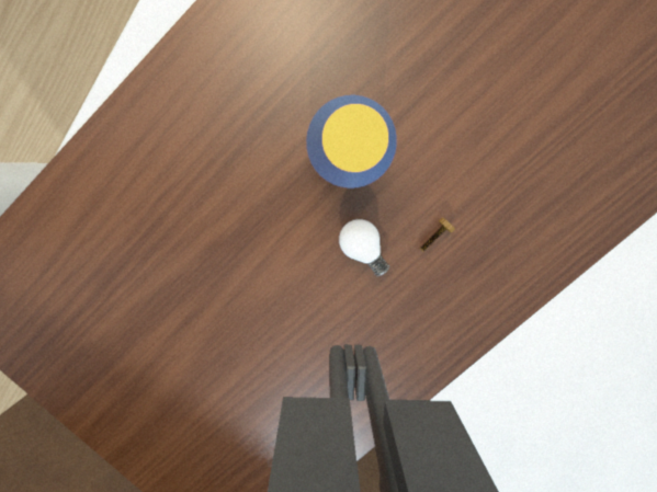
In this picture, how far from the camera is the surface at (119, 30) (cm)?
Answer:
100.2 centimetres.
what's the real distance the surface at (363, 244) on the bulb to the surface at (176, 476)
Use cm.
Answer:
Approximately 24.1 centimetres.
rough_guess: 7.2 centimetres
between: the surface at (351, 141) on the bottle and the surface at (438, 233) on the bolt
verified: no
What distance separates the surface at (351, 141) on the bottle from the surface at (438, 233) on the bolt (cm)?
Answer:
Around 12.3 centimetres, point to point.
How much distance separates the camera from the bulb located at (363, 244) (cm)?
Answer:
I'd estimate 26.8 centimetres.
